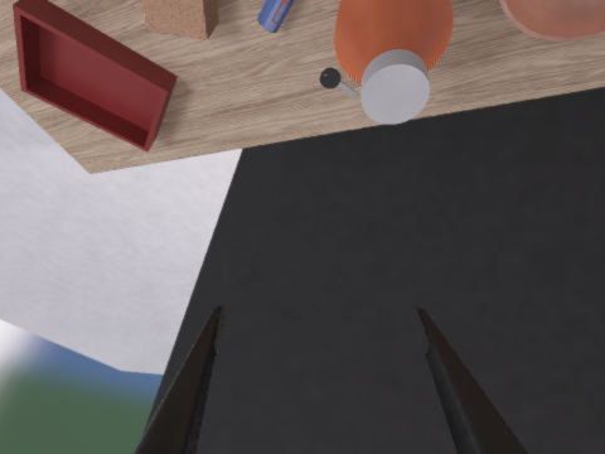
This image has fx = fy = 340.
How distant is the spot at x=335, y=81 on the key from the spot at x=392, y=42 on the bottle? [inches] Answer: 8
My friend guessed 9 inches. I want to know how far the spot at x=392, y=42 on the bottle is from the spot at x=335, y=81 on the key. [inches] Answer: 8
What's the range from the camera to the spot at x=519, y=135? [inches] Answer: 31
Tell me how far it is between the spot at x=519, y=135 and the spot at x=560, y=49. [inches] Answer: 21
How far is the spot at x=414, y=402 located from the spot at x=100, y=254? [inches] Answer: 86
